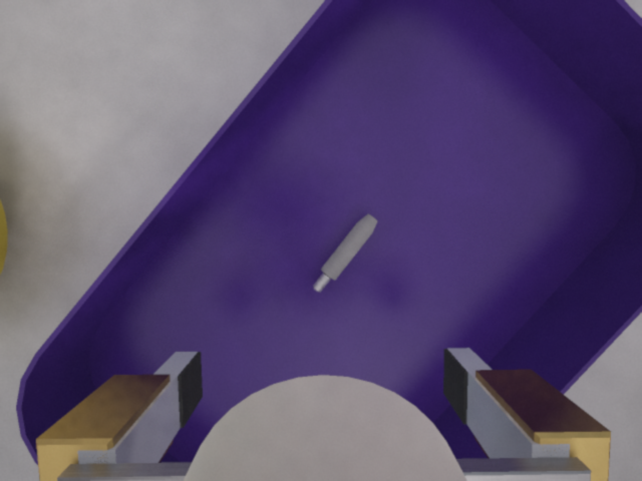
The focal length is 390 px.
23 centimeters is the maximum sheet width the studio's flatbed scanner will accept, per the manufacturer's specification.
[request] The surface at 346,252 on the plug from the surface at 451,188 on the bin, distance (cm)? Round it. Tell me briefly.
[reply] Close to 7 centimeters.
